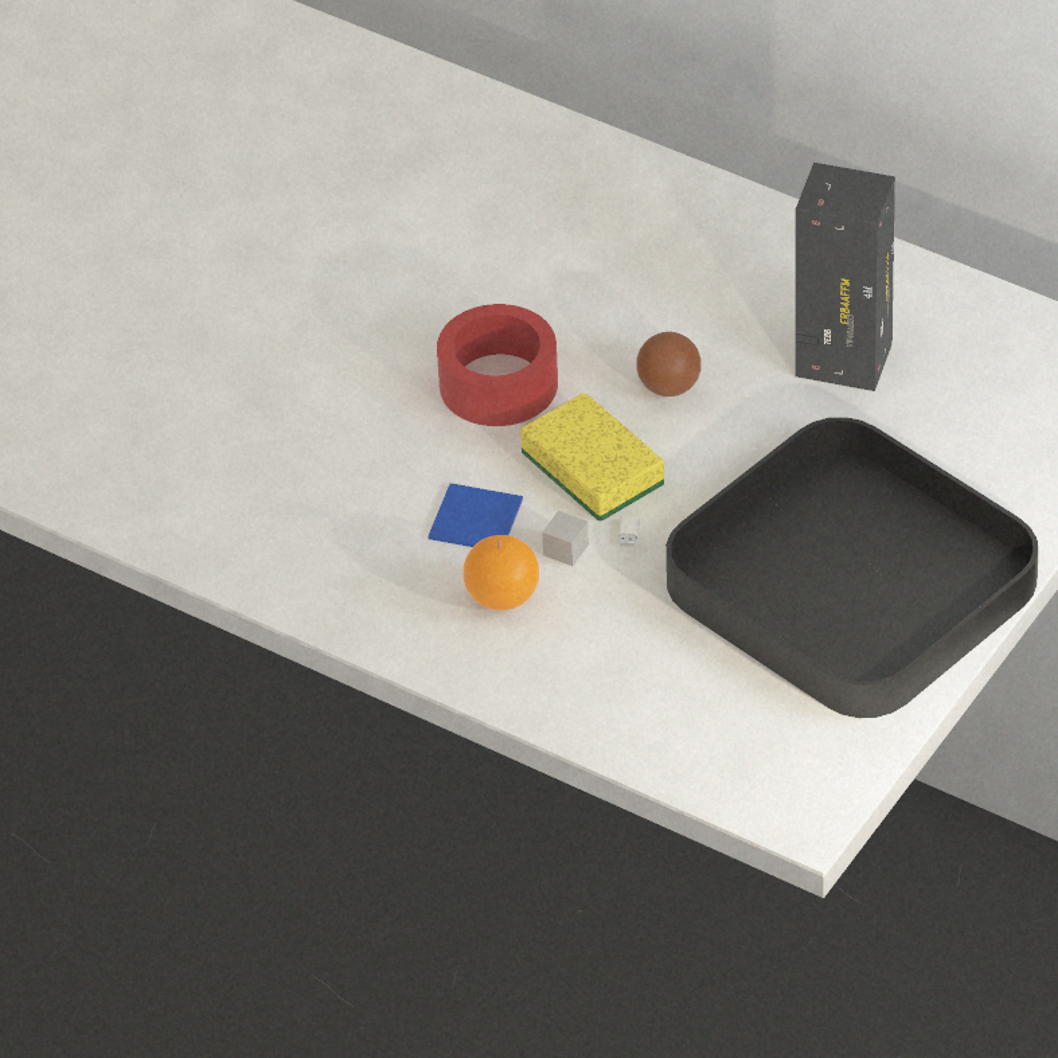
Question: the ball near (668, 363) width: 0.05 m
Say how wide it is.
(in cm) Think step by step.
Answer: Physical size = 5.0 cm, as given
There's nothing to calculate: the width is 5.0 cm.
